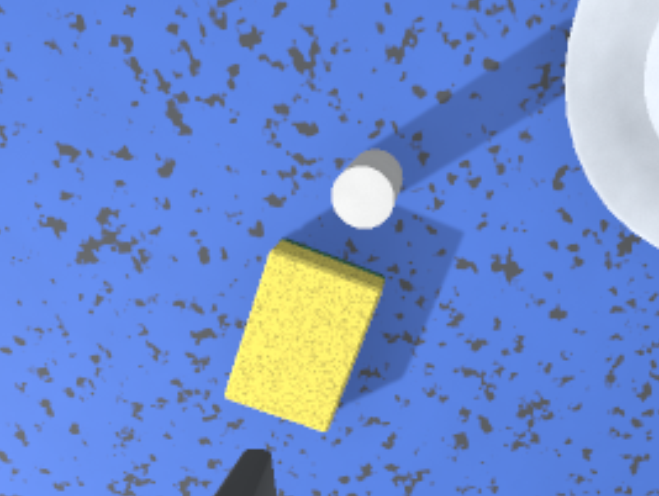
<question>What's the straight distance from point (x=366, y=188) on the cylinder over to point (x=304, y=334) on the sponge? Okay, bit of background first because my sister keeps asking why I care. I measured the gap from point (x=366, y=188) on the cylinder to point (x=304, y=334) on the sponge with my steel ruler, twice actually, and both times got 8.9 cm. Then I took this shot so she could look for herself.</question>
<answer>It's 8.9 cm.</answer>
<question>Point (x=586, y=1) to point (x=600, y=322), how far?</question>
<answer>15.3 cm</answer>
